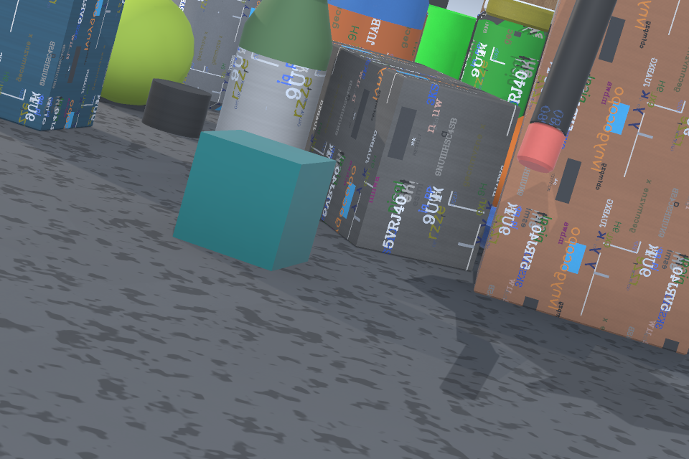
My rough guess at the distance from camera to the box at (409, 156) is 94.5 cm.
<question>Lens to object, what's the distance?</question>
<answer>About 78.3 cm.</answer>
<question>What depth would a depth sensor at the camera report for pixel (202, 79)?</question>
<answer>About 114 cm.</answer>
